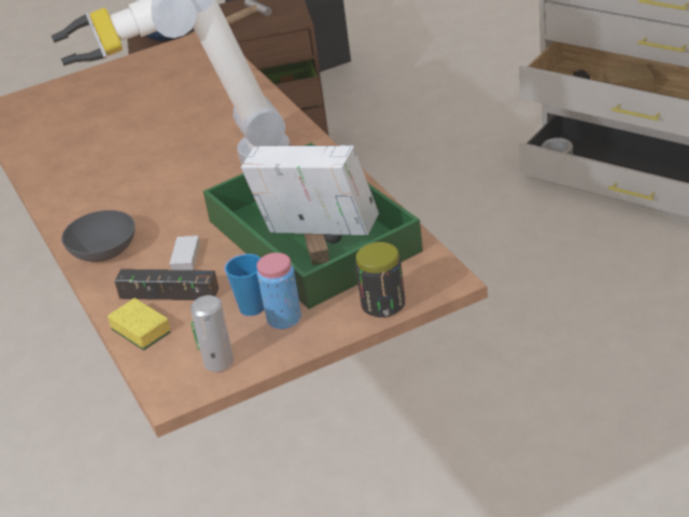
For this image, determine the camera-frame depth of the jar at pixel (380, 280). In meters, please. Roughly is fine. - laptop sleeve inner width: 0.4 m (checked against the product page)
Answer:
Approximately 2.2 m.
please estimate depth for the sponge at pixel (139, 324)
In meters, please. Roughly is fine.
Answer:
Approximately 2.3 m.
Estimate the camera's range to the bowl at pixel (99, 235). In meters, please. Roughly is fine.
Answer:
Approximately 2.6 m.
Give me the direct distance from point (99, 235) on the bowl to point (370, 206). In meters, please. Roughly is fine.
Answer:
Approximately 0.6 m.
